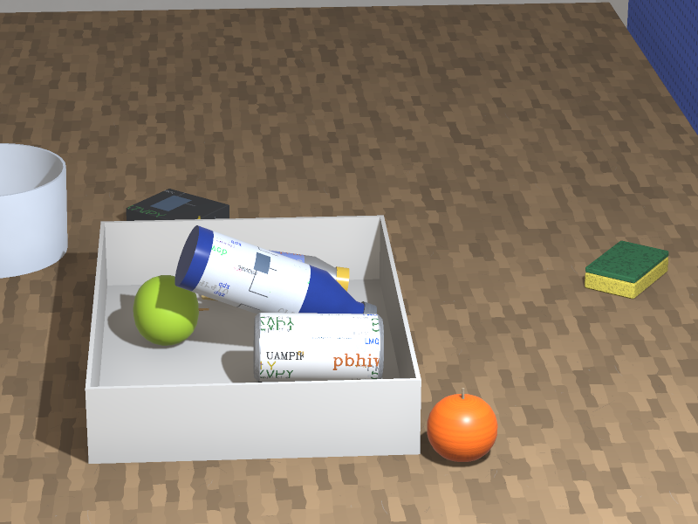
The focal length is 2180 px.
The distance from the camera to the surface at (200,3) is 5.05 m.
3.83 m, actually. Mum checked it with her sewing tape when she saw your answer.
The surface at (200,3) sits 3.83 m from the camera.
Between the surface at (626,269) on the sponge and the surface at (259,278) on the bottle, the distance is 0.34 m.
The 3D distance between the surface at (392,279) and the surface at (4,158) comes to 0.41 m.
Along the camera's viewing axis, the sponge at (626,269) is 1.76 m out.
